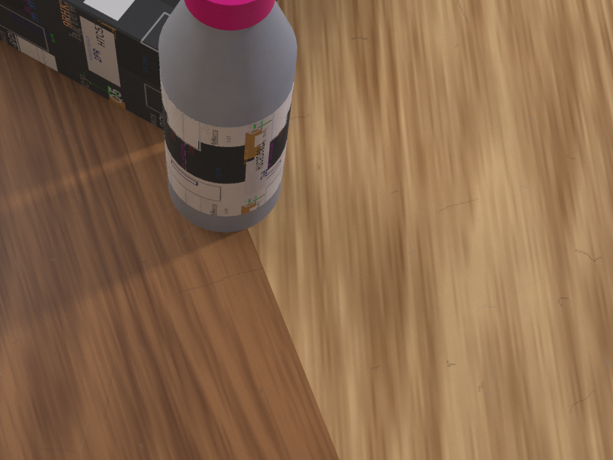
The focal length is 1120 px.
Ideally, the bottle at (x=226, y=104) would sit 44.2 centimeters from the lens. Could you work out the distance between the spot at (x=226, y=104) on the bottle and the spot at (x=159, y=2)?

8.5 centimeters

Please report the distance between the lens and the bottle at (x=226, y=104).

37.7 centimeters

